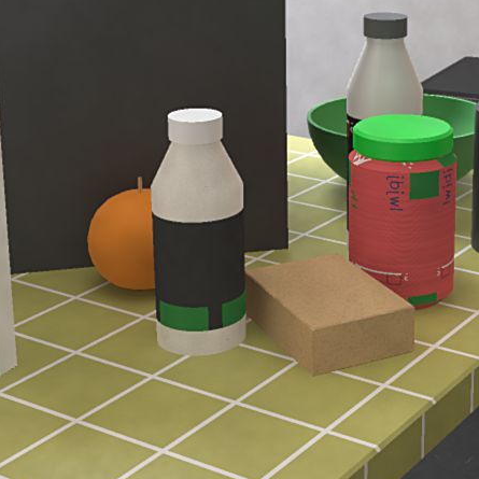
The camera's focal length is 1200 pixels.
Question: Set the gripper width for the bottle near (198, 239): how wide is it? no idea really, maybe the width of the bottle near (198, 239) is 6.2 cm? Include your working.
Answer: Distance ≈ 68.2 cm
Edges: (153, 233), (244, 230)
Size in the image = sqrt((244 - 153)^2 + (233 - 230)^2) = 91 px
Actual size = distance * size in the image / focal length = 68.2 * 91 / 1200 = 5.2 cm
